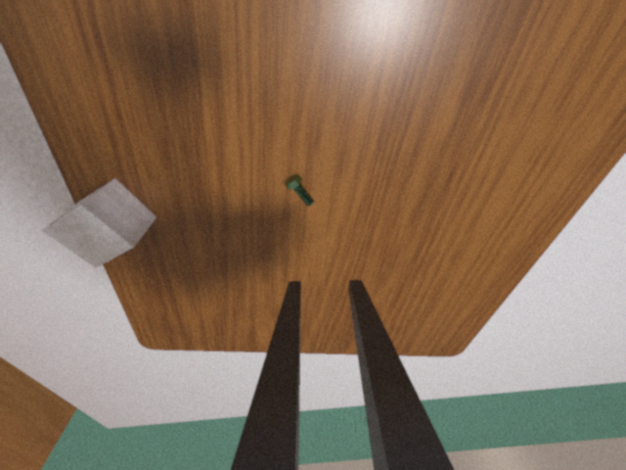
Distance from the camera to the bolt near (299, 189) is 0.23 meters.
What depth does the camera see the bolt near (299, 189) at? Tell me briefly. The bolt near (299, 189) is at a depth of 0.23 meters.
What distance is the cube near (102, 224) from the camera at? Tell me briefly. Seen from the camera, the cube near (102, 224) lies at a depth of 0.202 meters.
